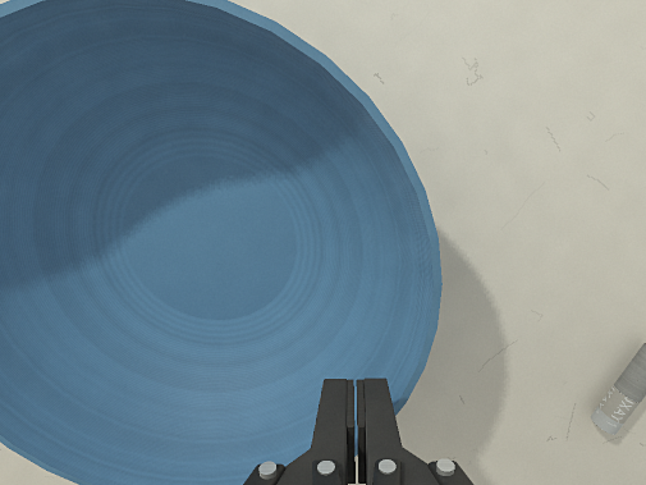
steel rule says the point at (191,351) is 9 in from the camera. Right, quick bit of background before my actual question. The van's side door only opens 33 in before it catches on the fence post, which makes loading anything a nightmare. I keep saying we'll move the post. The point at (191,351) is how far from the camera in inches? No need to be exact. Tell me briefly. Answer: According to the information above, 9 in.
